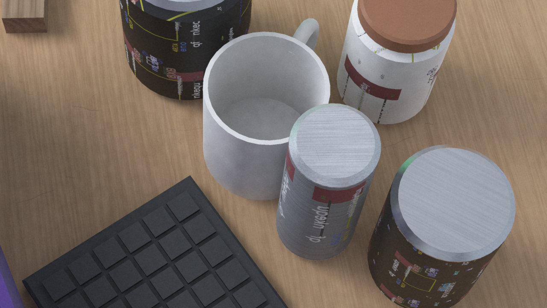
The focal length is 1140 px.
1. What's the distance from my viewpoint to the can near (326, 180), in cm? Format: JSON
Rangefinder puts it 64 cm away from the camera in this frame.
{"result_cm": 64}
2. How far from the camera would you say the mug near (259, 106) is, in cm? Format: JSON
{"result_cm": 80.1}
